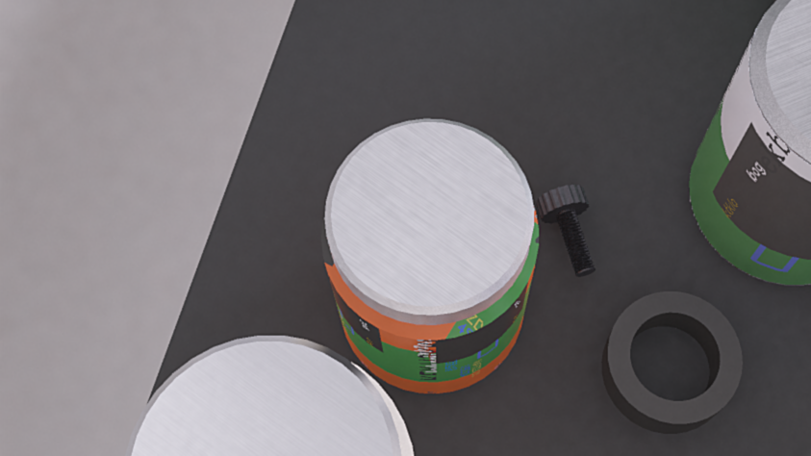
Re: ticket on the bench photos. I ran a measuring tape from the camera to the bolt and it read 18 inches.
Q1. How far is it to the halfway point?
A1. 9 inches

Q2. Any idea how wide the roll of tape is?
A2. 2 inches

